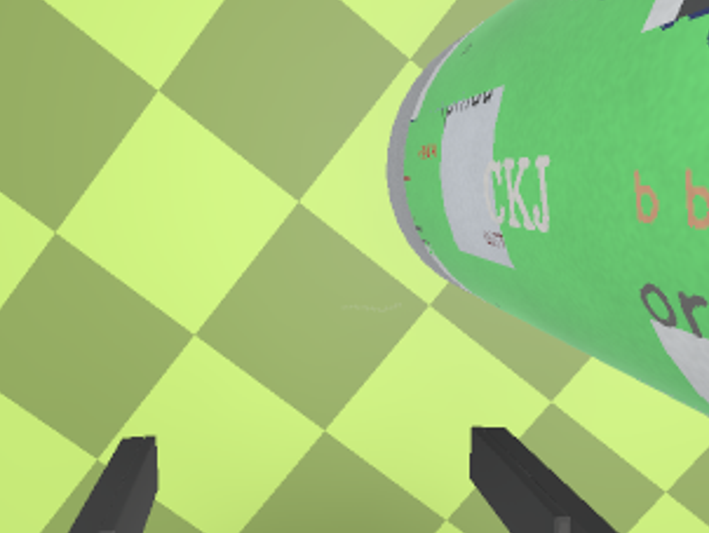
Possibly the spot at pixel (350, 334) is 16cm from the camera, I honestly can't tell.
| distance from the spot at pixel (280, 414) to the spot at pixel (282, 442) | 0.7cm |
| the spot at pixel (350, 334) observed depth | 13.3cm |
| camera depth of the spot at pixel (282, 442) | 13.3cm |
